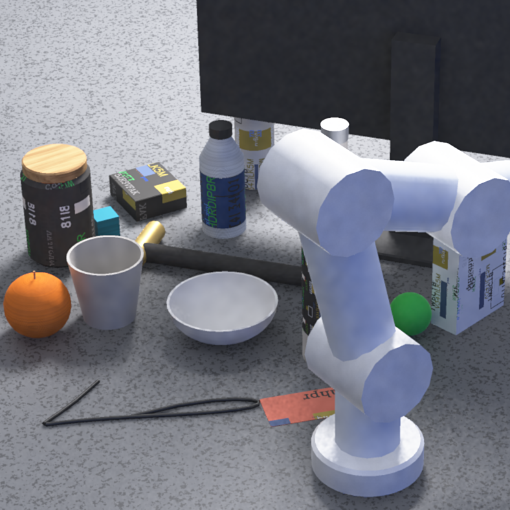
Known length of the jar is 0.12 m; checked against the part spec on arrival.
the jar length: 0.12 m.
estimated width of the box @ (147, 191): 0.07 m.
